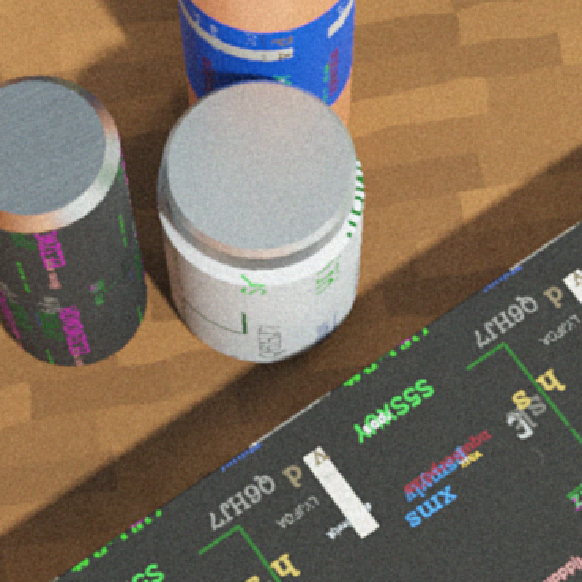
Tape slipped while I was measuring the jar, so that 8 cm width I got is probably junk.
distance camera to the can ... 64 cm
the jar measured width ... 7 cm
